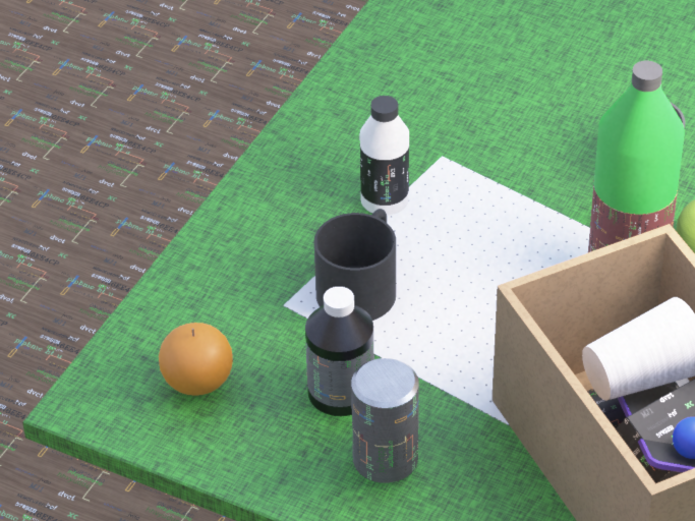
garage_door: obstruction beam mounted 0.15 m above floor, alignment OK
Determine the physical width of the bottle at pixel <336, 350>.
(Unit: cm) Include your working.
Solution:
Distance ≈ 230.2 cm
Endpoints: (306, 351), (373, 351)
Size in the image = 373 - 306 = 67 px
Focal length ≈ 2270 px
Real size = distance · size in the image / focal length = 230.2 · 67 / 2270 = 6.8 cm
